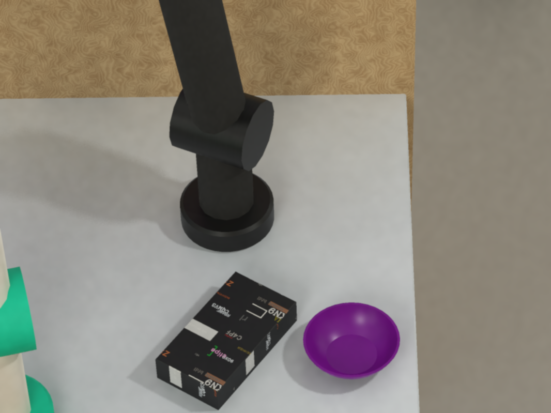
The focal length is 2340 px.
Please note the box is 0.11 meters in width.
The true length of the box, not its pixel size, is 0.19 meters.
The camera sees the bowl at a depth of 3.22 meters.
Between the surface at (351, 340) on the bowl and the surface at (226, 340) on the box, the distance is 0.18 meters.
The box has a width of 0.11 meters.
